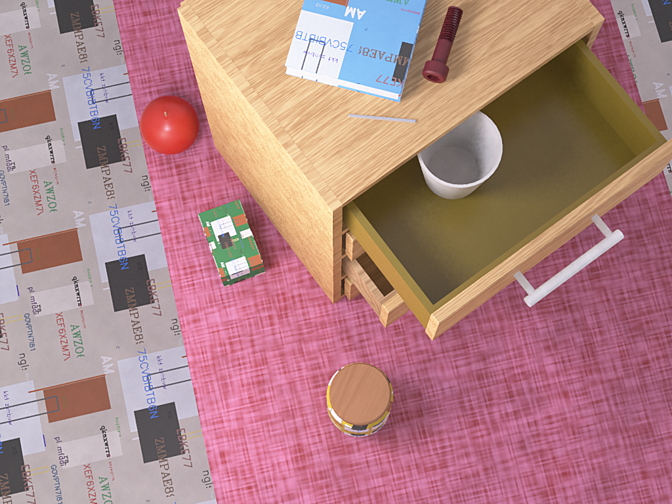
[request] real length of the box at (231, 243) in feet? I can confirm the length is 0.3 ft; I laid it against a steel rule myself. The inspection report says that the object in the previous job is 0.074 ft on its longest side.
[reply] 0.3 ft
